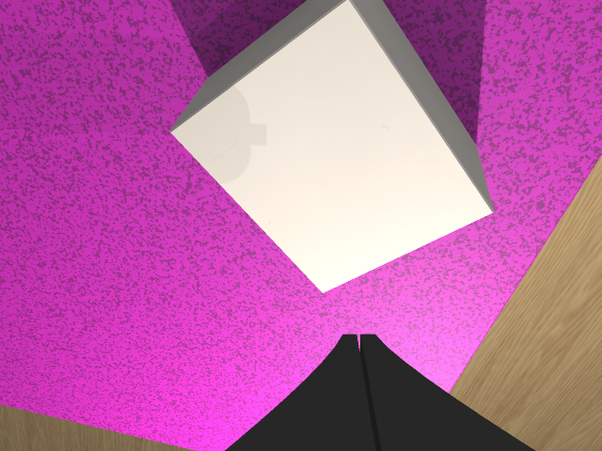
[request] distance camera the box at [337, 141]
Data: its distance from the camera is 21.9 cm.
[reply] 21.9 cm from the camera.
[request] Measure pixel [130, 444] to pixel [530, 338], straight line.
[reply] Straight line: 138.4 cm.
